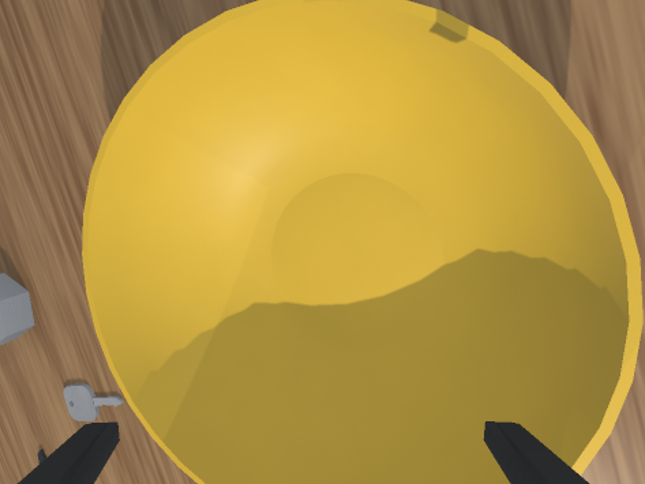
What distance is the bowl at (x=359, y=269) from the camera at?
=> 22.2 centimeters
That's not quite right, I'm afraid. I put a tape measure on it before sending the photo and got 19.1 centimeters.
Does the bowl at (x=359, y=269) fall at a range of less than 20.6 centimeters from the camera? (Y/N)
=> Y
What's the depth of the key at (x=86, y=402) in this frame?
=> 26 centimeters
